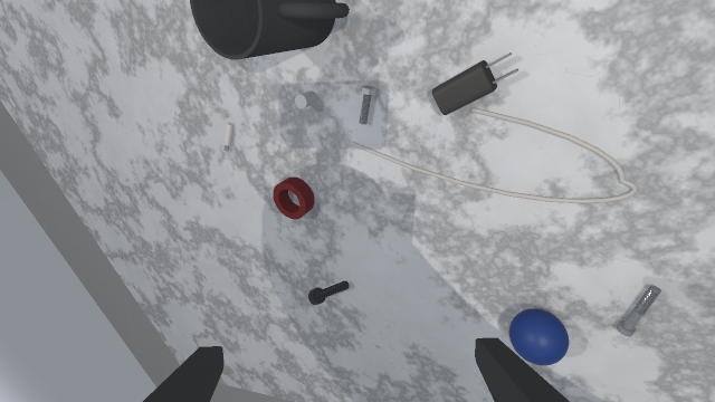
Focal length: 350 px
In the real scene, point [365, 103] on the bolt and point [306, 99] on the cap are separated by 62 mm, point to point.
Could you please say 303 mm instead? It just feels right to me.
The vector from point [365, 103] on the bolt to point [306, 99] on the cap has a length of 62 mm.
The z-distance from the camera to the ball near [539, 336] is 313 mm.
